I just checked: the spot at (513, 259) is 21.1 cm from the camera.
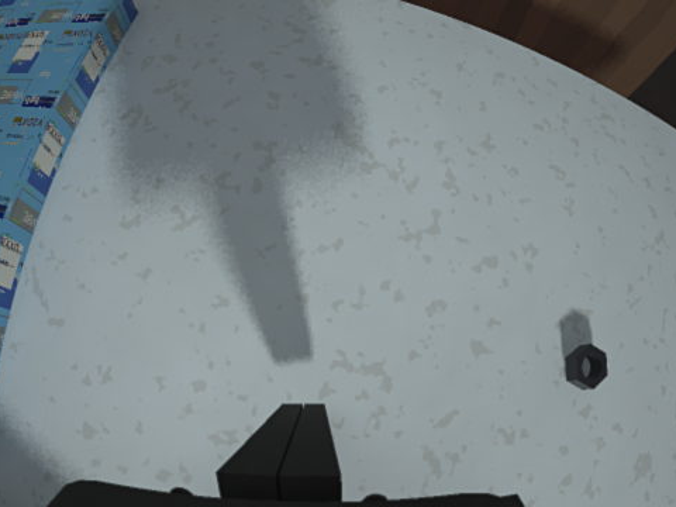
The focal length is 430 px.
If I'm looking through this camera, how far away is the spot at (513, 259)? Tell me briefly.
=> 21.1 cm, as you mentioned.
